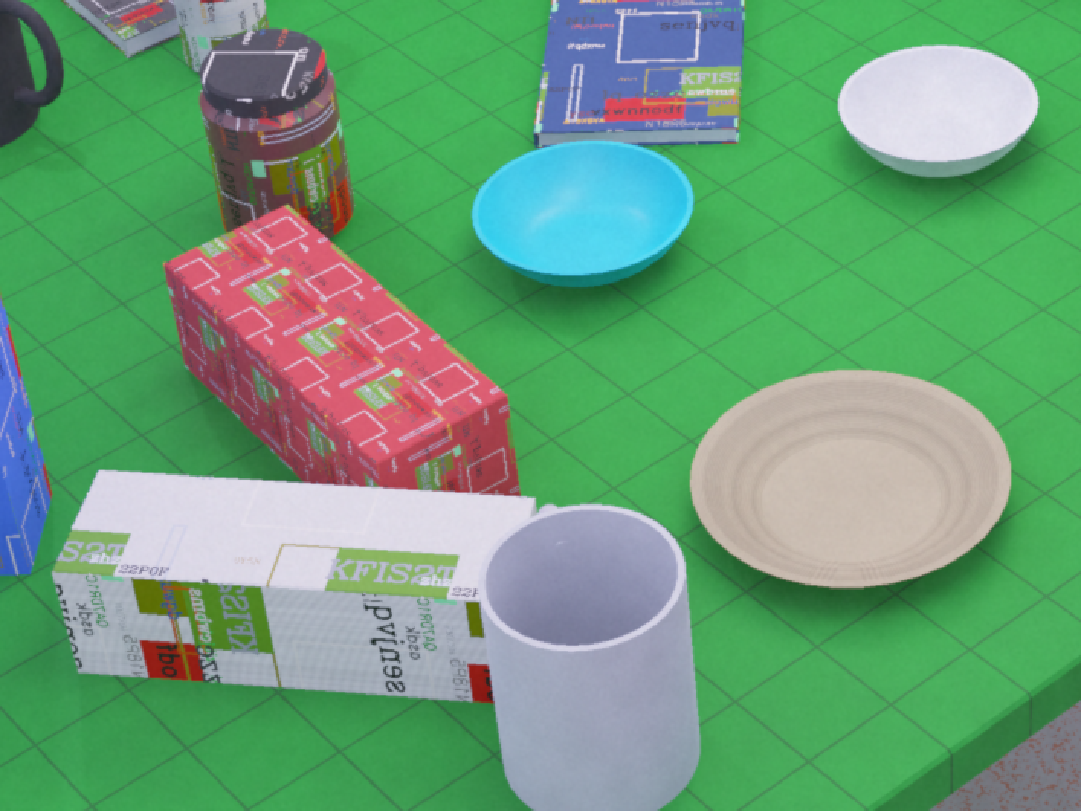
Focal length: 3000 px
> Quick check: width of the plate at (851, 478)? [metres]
0.16
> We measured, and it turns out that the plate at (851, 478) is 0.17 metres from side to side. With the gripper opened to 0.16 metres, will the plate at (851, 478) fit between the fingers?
No.
